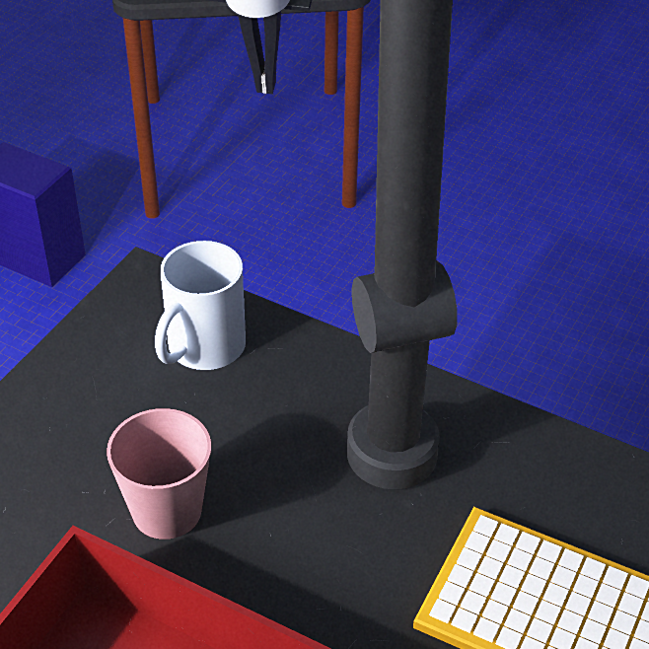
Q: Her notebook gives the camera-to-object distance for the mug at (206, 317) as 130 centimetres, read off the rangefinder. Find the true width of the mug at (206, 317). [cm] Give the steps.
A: Distance from the camera ≈ 130.0 cm (from the question)
Edges: (164, 305), (244, 305)
Apparent size = 244 - 164 = 80 px
Focal length ≈ 1270 px
Physical size = distance from the camera × apparent size / focal length = 130.0 × 80 / 1270 = 8.2 cm
